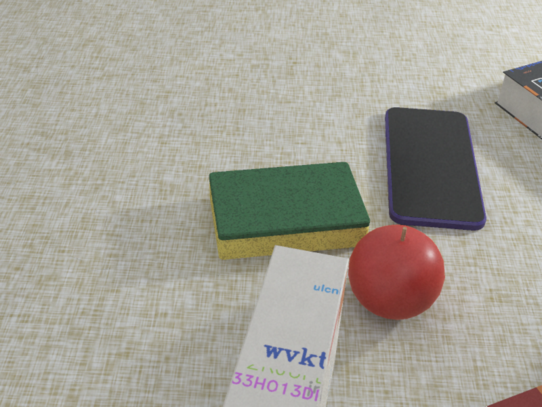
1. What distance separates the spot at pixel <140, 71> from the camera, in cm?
70
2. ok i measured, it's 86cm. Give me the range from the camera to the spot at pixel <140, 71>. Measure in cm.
86
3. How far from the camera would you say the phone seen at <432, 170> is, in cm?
72
